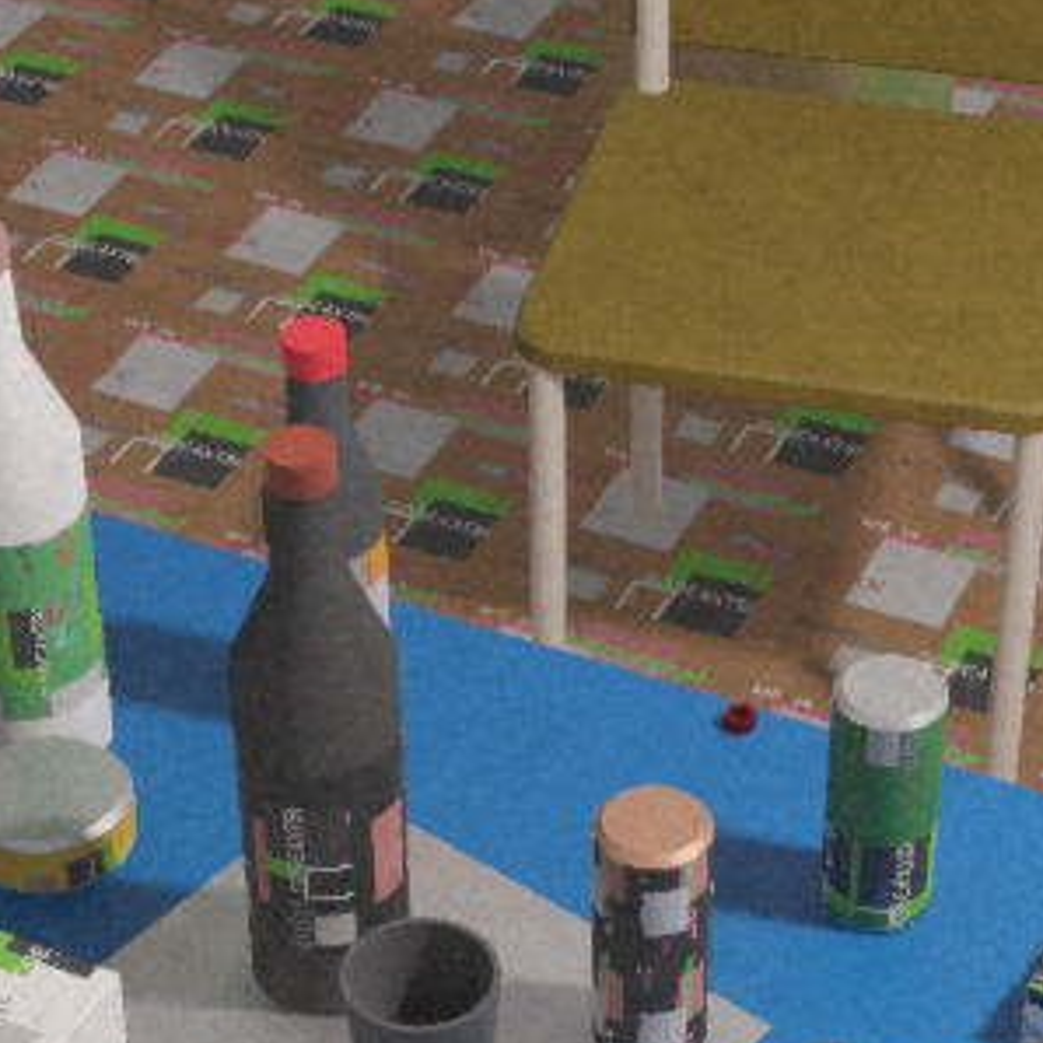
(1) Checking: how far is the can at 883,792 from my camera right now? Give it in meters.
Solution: 1.59 meters.
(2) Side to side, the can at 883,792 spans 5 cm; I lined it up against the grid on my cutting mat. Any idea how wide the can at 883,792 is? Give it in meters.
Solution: 0.05 meters.
